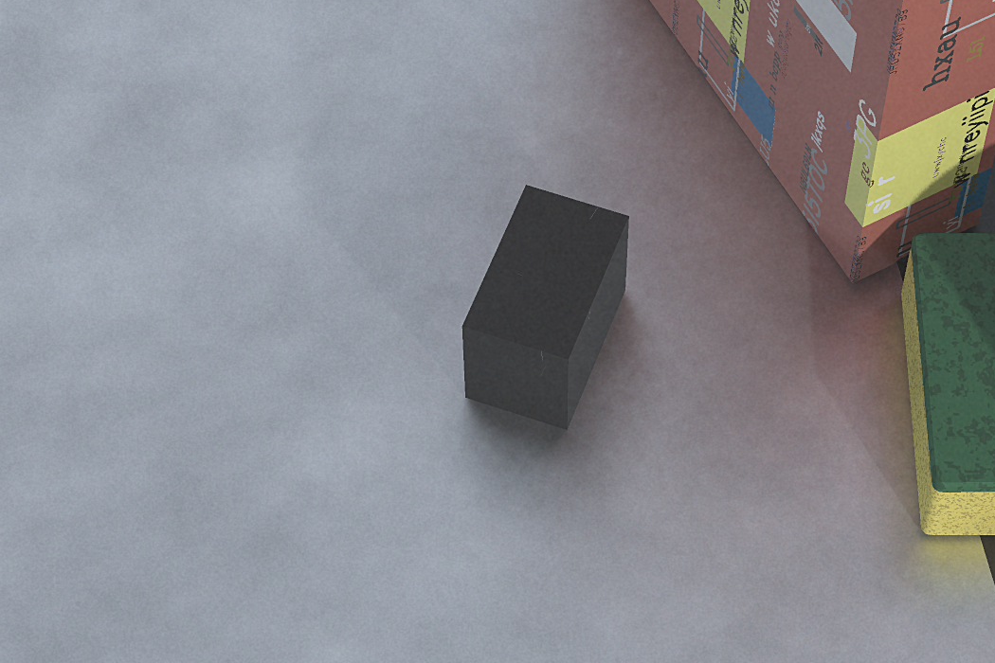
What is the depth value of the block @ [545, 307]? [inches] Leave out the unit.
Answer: 36.2
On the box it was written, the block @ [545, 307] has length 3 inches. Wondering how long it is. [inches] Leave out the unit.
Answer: 3
